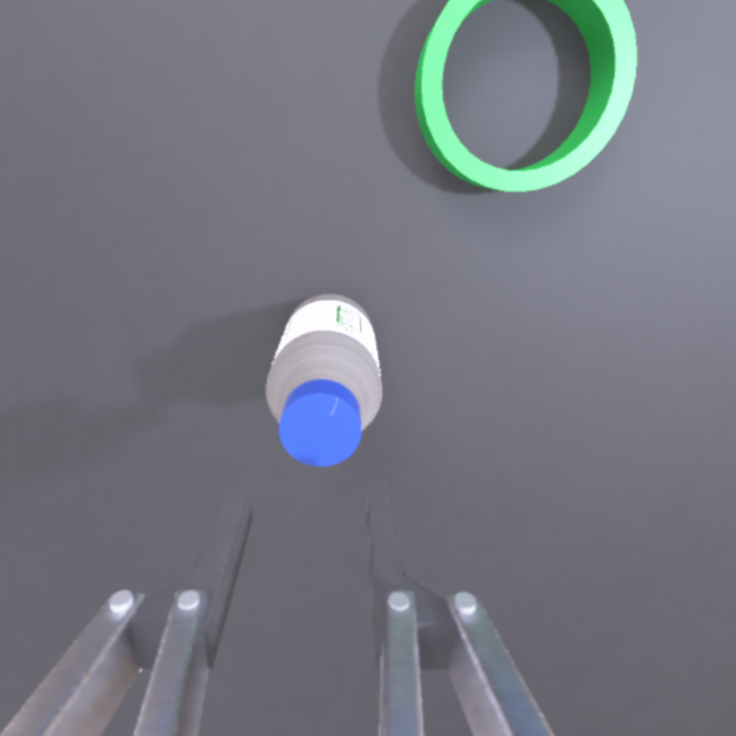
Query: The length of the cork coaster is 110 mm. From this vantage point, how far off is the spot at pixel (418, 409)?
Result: 305 mm, roughly.
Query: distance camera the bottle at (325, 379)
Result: The bottle at (325, 379) sits about 190 mm away.
